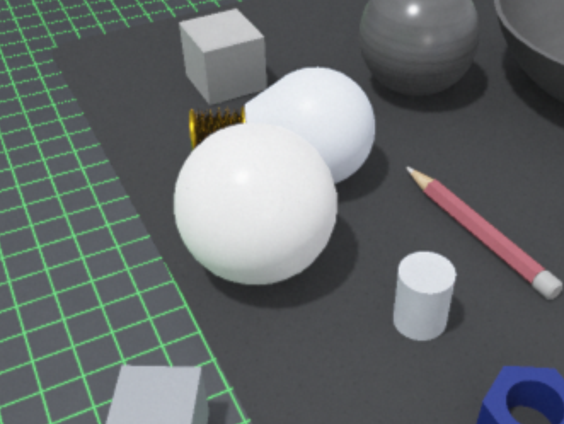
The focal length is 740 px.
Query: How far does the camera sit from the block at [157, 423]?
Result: 0.241 metres.
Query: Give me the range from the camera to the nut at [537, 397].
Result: 0.264 metres.
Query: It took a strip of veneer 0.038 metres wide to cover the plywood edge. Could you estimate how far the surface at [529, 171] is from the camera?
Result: 0.372 metres.
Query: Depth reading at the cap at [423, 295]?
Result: 0.276 metres.
